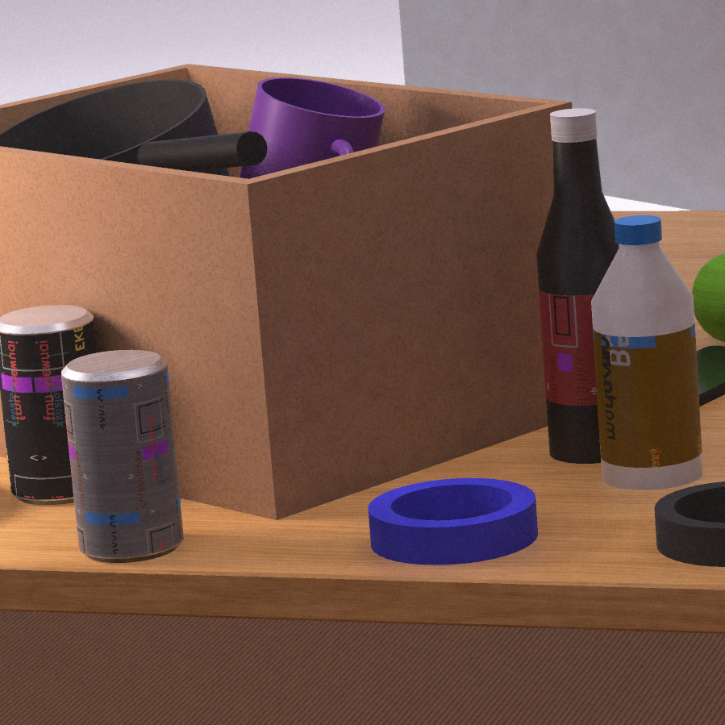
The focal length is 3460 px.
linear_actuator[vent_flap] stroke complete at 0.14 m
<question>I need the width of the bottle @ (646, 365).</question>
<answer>Around 0.07 m</answer>
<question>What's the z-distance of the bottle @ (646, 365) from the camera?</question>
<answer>Around 2.2 m</answer>
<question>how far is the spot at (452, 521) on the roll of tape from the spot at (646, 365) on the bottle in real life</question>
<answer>Around 0.18 m</answer>
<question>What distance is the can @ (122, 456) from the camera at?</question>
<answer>Around 2.13 m</answer>
